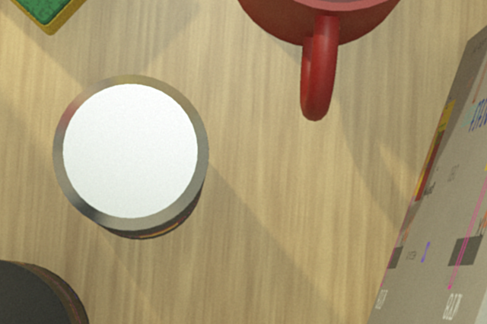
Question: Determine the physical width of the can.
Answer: approx. 5.4 centimetres

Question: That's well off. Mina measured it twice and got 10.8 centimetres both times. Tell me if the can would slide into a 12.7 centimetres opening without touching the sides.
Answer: yep

